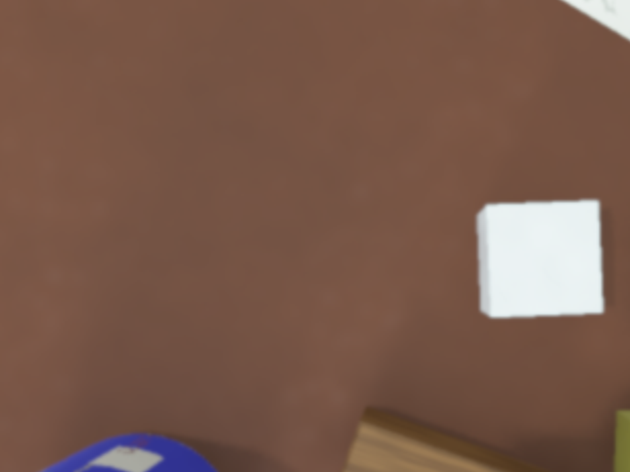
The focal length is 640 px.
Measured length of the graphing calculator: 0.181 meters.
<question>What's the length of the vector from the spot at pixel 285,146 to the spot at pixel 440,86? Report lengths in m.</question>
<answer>0.064 meters</answer>
